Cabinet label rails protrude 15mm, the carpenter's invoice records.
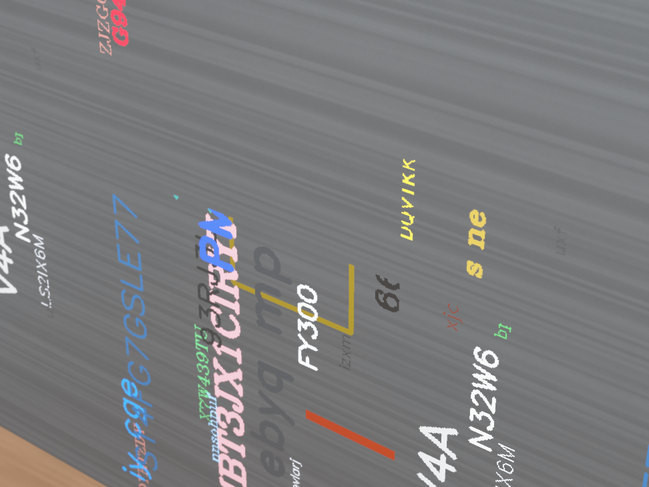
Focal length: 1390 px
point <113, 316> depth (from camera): 373mm
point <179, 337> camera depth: 358mm
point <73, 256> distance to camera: 373mm
